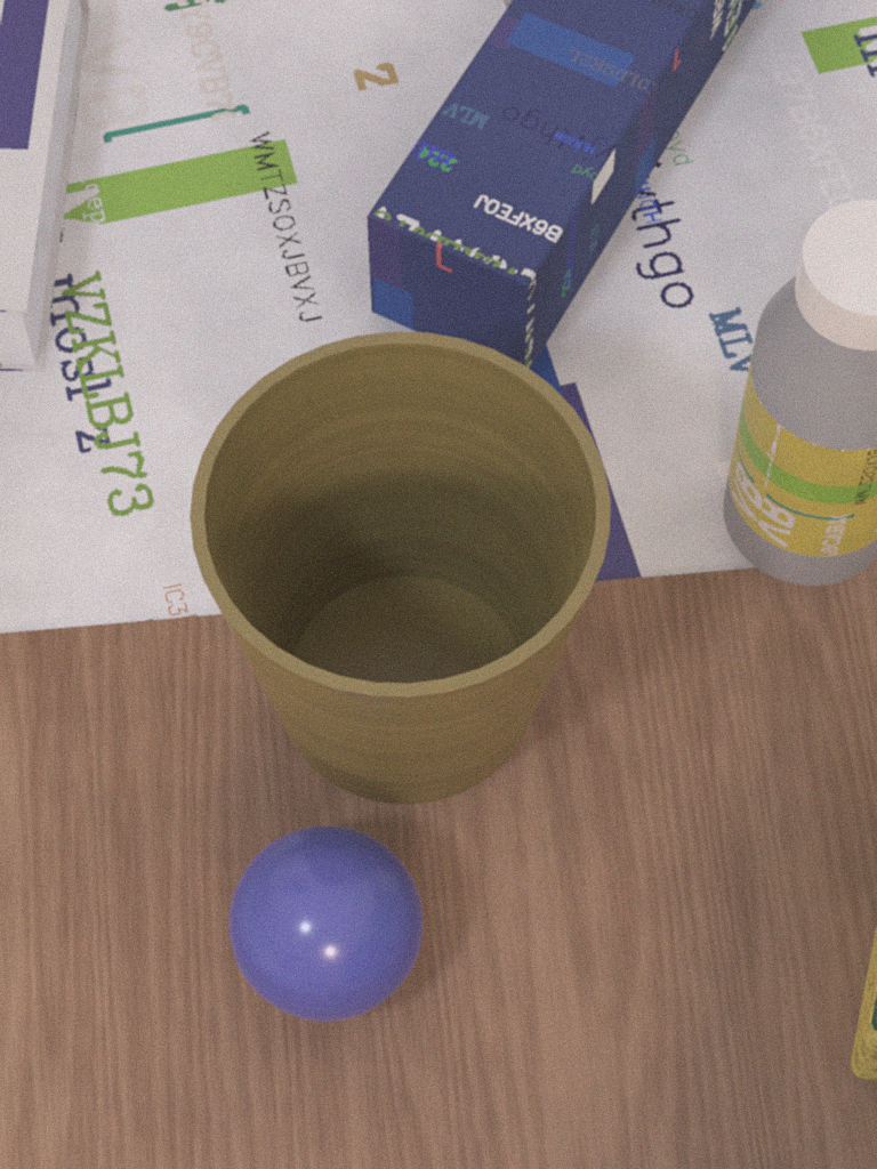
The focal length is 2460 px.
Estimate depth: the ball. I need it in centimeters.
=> 52.1
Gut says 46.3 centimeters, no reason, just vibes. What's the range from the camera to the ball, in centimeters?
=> 52.1
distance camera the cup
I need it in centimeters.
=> 59.6
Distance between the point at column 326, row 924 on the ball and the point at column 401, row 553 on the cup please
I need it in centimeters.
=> 11
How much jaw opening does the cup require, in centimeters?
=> 8.6
